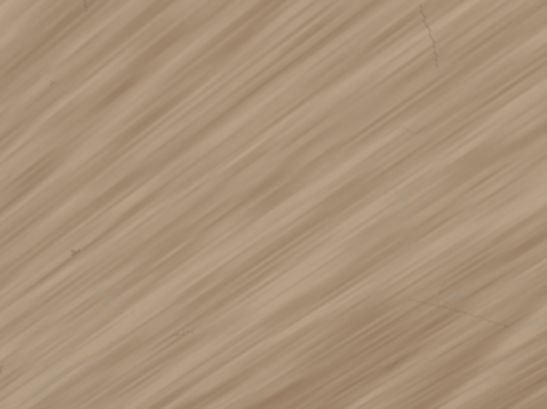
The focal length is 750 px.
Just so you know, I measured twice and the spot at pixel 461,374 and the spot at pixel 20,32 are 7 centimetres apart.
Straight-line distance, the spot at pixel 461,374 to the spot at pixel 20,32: 7 centimetres.
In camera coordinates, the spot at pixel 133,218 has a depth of 9 centimetres.
